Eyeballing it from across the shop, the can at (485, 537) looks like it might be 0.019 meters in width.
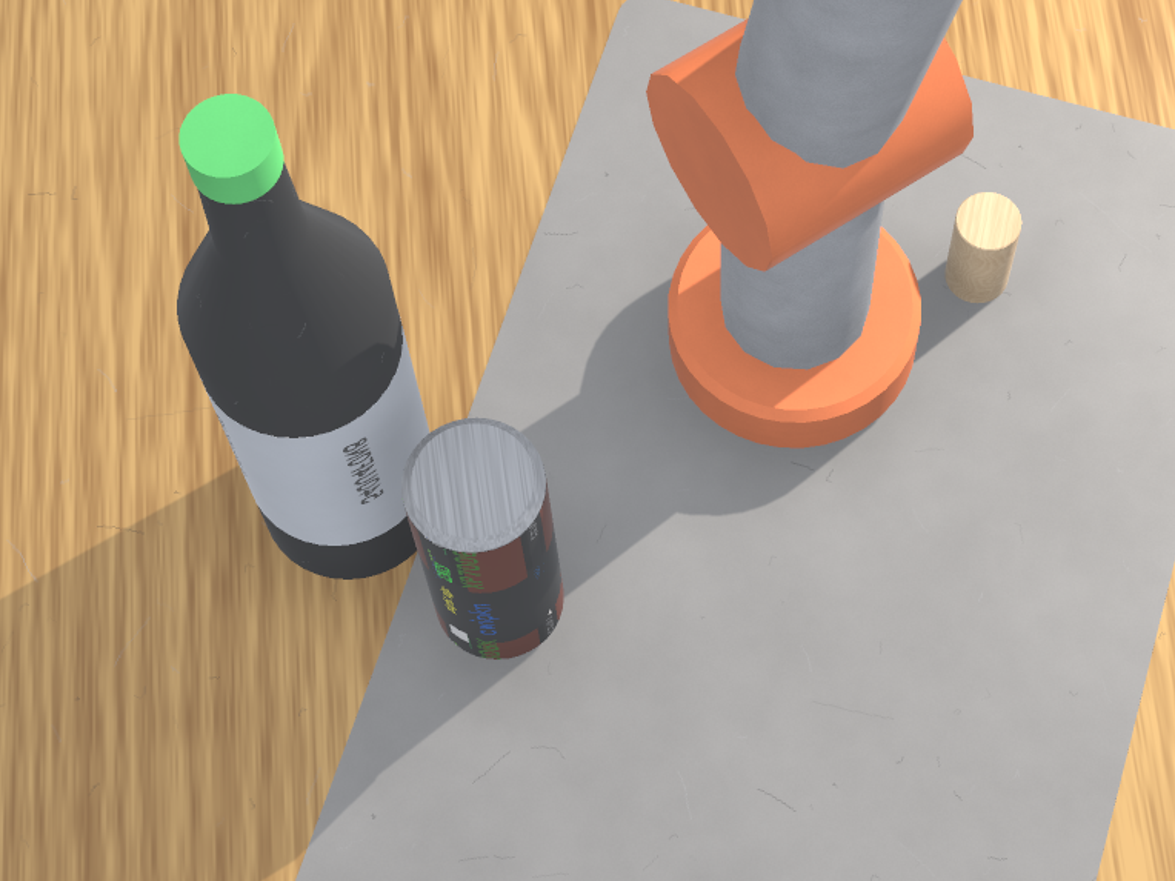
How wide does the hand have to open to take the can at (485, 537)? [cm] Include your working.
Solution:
Depth ≈ 92.7 cm
Opposite edges: (418, 555), (552, 522)
Size in the image = √((552 - 418)² + (555 - 522)²) = 138 px
Focal length ≈ 2500 px
Real size = depth × size in the image / focal length = 92.7 × 138 / 2500 = 5.1 cm
